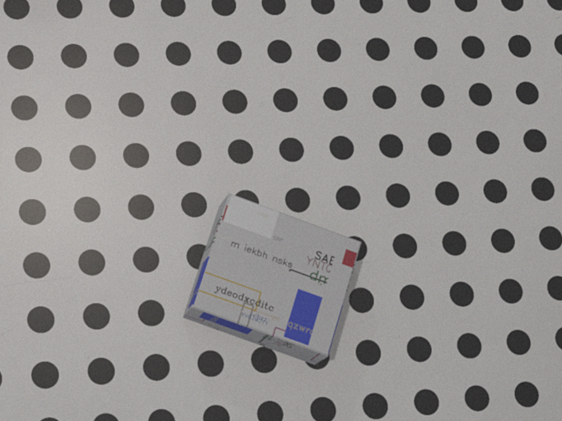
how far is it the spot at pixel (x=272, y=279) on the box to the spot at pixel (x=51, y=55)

7.5 in

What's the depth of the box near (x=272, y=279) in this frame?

36.7 in

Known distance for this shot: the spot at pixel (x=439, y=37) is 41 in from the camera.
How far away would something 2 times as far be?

82 in

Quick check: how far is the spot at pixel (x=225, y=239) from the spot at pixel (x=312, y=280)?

2.2 in

